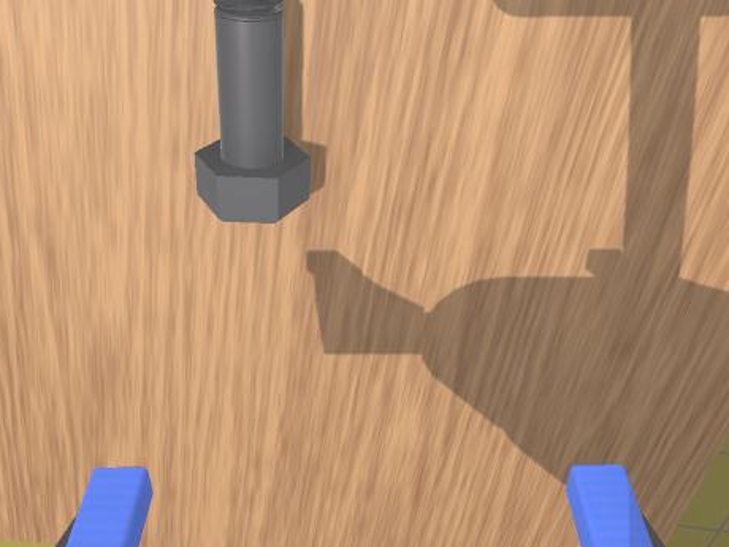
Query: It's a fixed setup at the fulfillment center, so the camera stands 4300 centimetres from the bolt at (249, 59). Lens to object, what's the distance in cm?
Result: About 17.1 centimetres, going by the photo. Is 4300 centimetres a typo?
